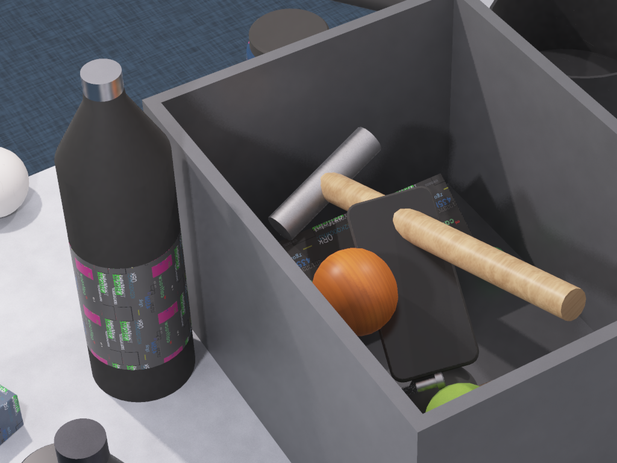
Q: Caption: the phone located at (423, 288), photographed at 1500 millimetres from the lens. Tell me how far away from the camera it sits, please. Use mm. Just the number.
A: 1500
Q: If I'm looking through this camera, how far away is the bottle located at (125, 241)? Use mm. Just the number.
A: 1461
